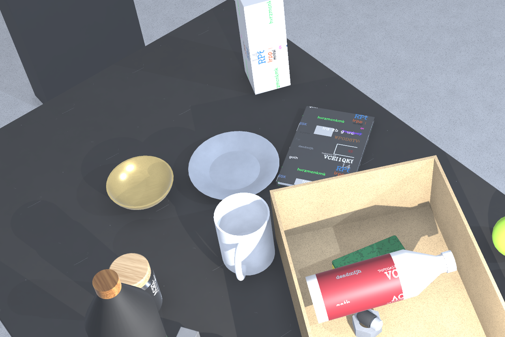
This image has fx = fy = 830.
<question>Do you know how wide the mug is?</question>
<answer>83 mm.</answer>
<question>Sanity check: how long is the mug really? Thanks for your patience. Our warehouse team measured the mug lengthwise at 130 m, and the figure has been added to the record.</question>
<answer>About 130 mm, going by the photo. Is 130 m a typo?</answer>
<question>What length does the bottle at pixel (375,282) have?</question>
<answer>208 mm.</answer>
